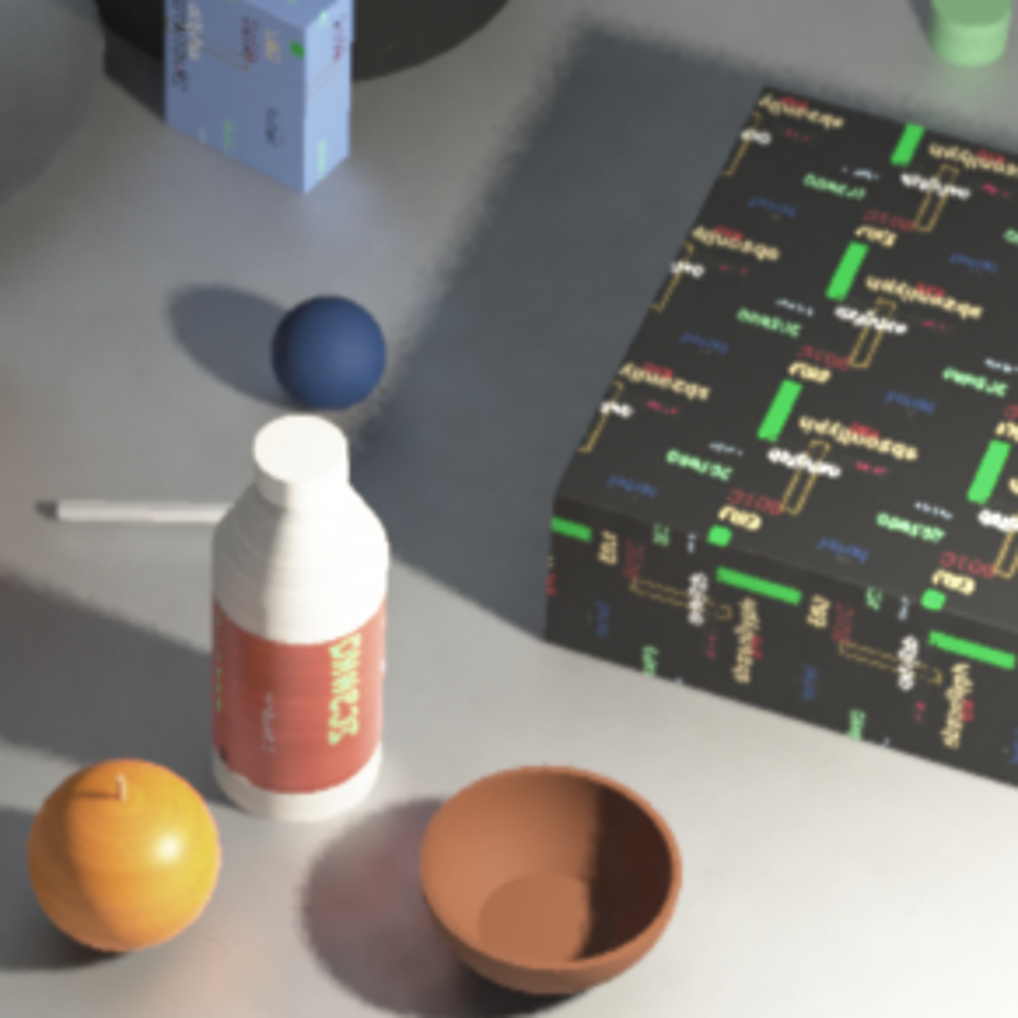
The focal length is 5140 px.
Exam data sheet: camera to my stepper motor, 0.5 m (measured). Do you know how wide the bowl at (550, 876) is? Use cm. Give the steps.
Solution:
Distance: about 171.3 cm
Opposite edges: (421, 879), (680, 879)
Size in pixels = 680 - 421 = 259 px
Physical size = distance * size in pixels / focal length = 171.3 * 259 / 5140 = 8.6 cm
